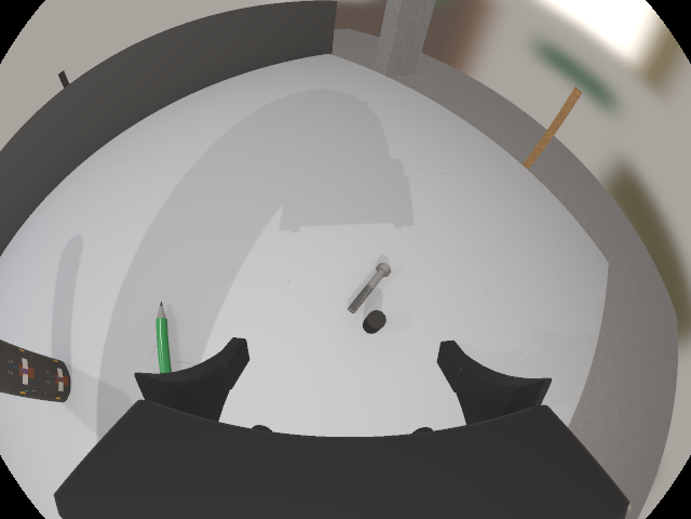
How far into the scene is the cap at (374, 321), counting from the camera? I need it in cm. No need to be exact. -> 19 cm
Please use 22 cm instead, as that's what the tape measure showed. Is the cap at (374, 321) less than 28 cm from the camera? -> Yep
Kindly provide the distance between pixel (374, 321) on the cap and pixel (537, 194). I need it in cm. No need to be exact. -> 45 cm
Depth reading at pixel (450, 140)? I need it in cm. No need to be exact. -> 43 cm
